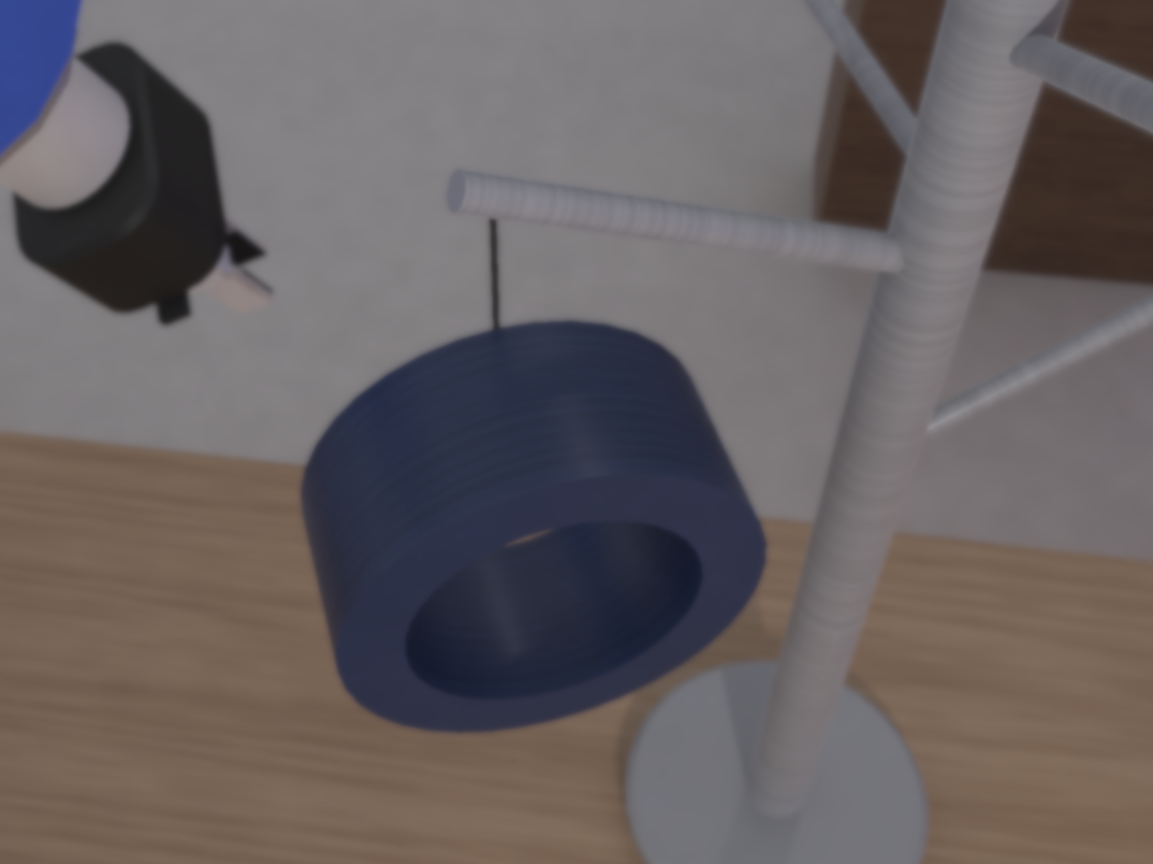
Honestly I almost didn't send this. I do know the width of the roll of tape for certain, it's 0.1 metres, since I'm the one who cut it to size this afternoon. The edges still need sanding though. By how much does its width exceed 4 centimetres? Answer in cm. 6
